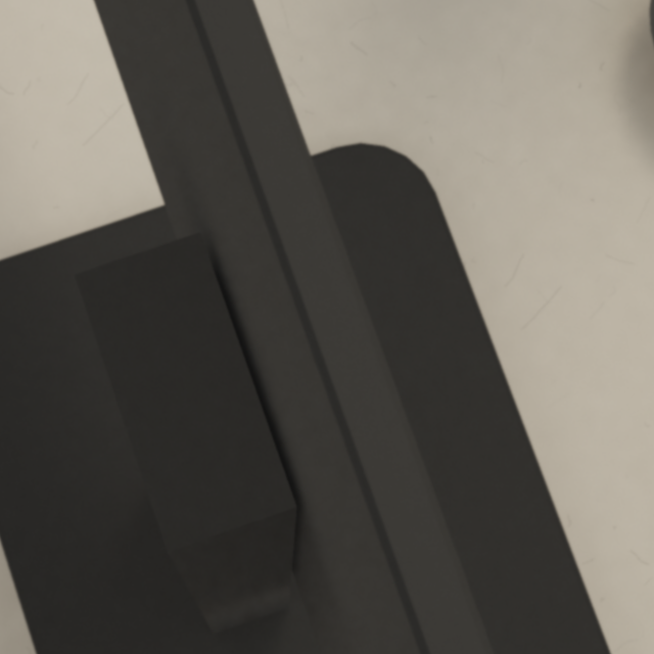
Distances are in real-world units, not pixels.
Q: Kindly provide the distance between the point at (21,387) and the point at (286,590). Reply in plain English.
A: Close to 134 mm.
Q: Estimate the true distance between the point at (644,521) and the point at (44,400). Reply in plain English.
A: Roughly 197 mm in a straight line.
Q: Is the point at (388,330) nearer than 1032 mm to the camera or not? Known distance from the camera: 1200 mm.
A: no
